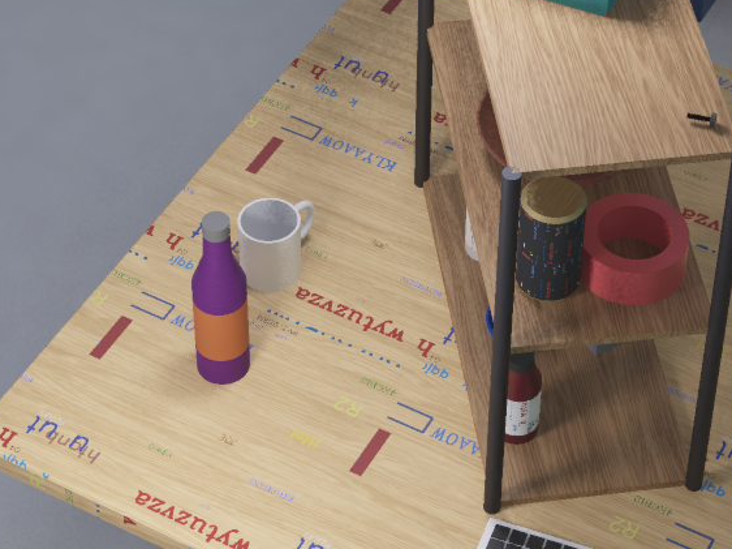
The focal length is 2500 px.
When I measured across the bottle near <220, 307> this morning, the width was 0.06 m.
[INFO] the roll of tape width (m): 0.11
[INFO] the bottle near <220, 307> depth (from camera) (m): 2.81
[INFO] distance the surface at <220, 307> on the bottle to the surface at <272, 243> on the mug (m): 0.16
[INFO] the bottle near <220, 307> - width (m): 0.06
